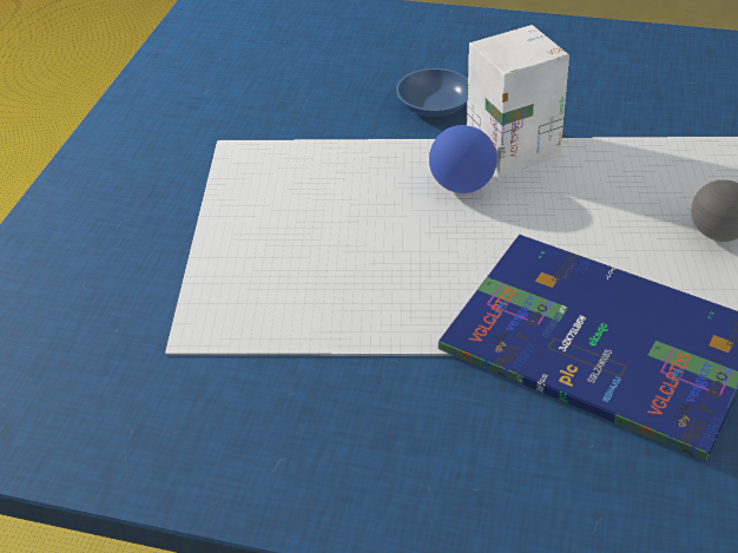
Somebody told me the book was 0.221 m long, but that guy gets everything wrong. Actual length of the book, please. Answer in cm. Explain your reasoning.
Distance from the camera ≈ 90.4 cm
Endpoints: (481, 284), (737, 391)
Span in the image = √((737 − 481)² + (391 − 284)²) = 277 px
Focal length ≈ 1090 px
Physical span = distance from the camera × span in the image ÷ focal length = 90.4 × 277 ÷ 1090 = 23.0 cm
